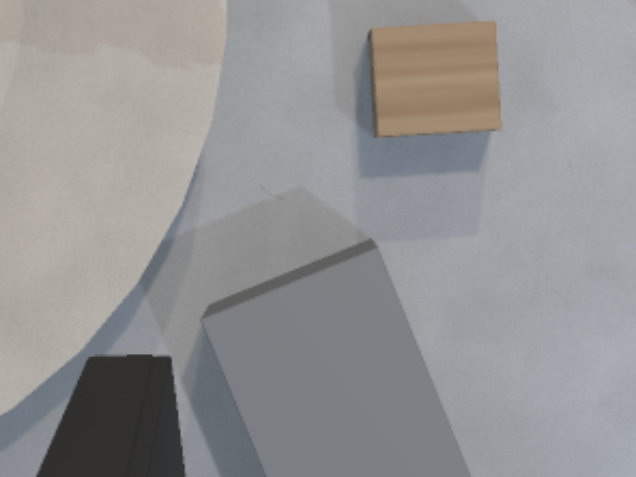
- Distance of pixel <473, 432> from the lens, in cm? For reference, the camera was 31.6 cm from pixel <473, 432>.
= 31.6
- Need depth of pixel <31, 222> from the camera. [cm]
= 30
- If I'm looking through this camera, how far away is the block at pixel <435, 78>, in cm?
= 29.3
